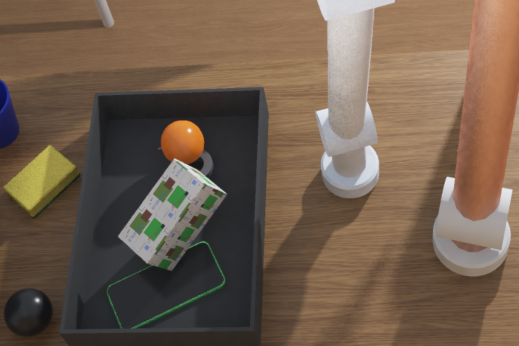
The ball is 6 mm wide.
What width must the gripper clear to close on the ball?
That 6 mm doesn't fit this picture. I'd estimate 6 cm.
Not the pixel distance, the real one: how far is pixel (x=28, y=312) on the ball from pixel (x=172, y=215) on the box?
Close to 23 cm.
